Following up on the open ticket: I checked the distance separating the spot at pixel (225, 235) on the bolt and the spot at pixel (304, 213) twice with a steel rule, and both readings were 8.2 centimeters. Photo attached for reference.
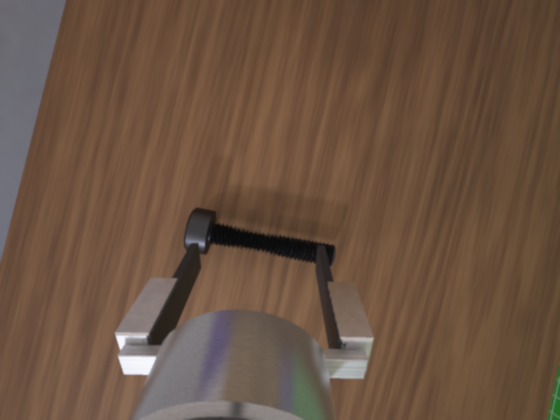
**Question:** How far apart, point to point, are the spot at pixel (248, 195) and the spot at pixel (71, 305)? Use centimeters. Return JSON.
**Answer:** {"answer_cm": 19.5}

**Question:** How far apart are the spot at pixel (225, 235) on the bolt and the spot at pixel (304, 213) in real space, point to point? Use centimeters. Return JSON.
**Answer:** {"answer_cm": 8.2}

